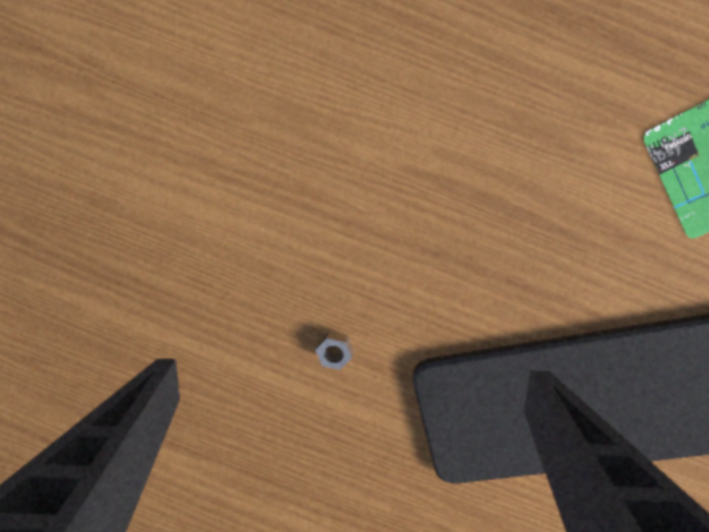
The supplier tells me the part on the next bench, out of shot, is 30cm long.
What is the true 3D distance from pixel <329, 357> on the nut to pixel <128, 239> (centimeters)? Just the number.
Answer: 11.7
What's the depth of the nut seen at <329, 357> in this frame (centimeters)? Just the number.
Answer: 30.3
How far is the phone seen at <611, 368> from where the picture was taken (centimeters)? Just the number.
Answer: 28.6
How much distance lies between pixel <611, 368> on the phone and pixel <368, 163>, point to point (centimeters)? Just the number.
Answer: 15
